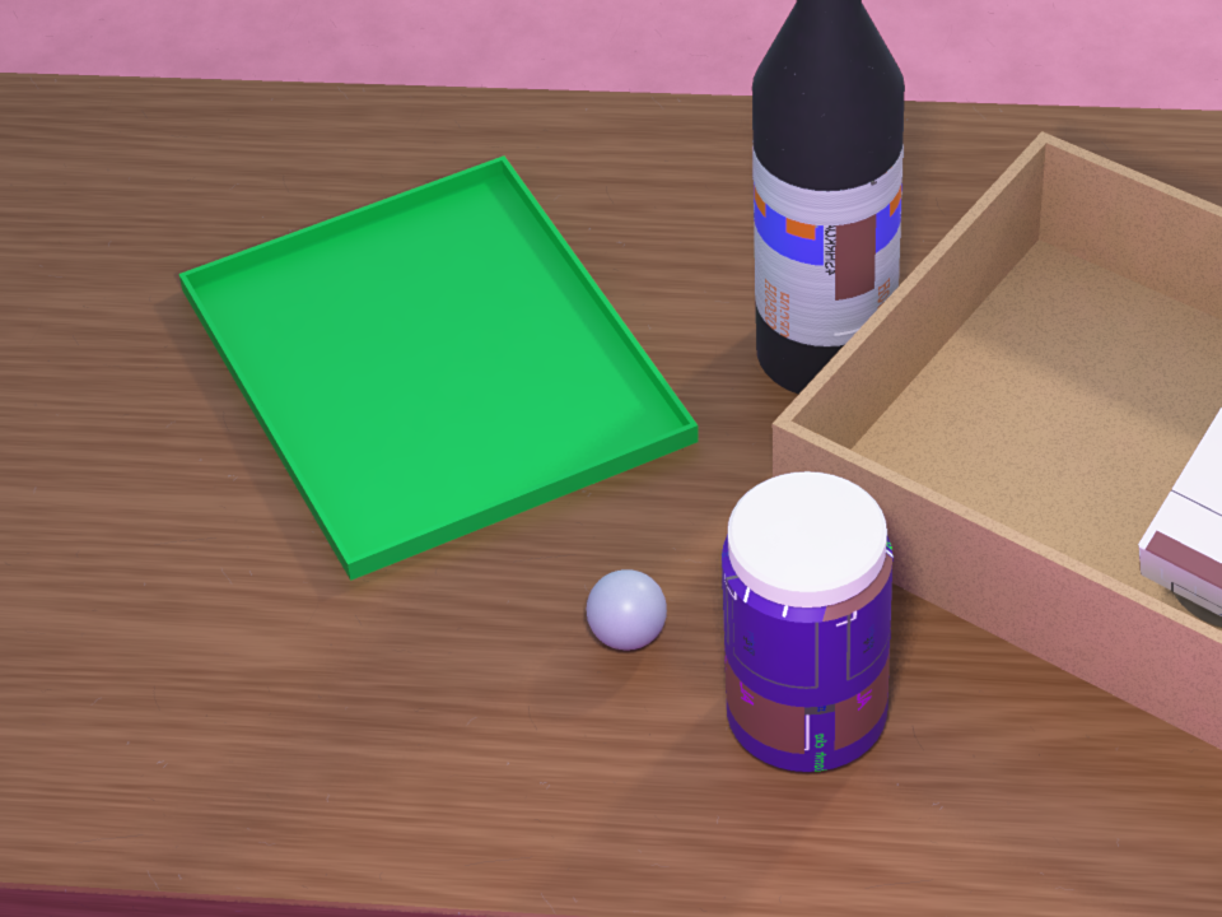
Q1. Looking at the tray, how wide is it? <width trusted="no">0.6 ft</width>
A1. 0.7 ft.

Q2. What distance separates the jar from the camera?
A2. 4.6 ft.

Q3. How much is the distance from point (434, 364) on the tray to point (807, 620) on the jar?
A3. 1.2 ft.

